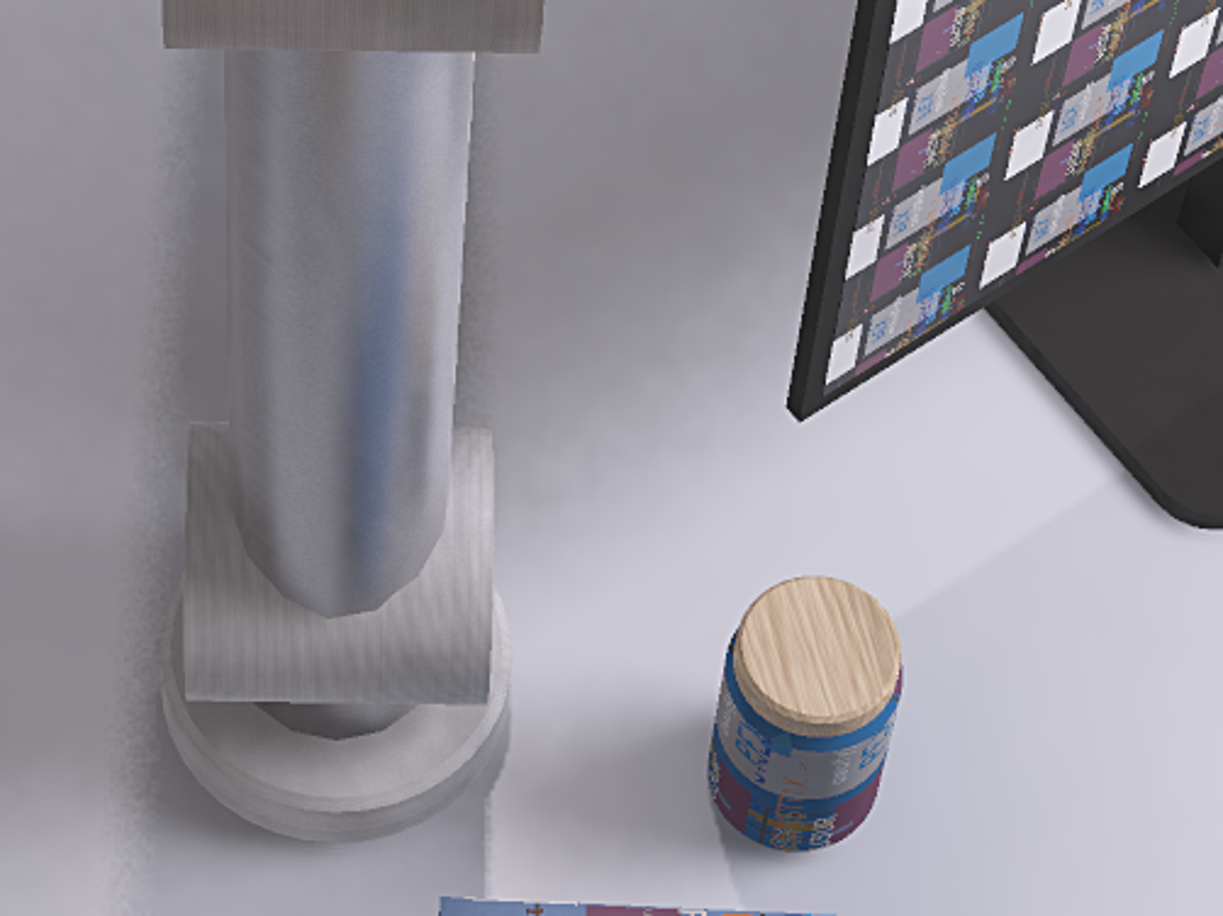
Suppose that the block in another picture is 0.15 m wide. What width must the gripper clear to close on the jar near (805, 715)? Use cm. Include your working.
Distance from the camera ≈ 181.0 cm
Opposite edges: (721, 698), (891, 729)
Size in pixels = √((891 - 721)² + (729 - 698)²) = 173 px
Focal length ≈ 5110 px
Physical size = distance from the camera × size in pixels / focal length = 181.0 × 173 / 5110 = 6.1 cm
